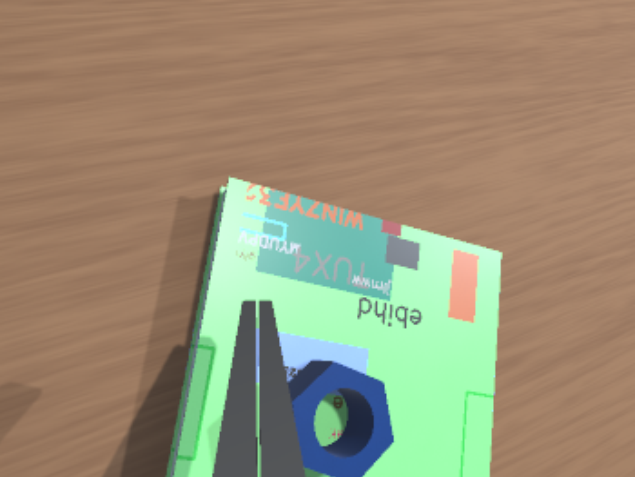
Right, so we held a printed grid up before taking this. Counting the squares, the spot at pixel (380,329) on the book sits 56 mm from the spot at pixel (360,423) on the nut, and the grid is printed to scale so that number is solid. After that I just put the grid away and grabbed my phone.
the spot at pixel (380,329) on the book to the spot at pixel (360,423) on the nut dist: 56 mm
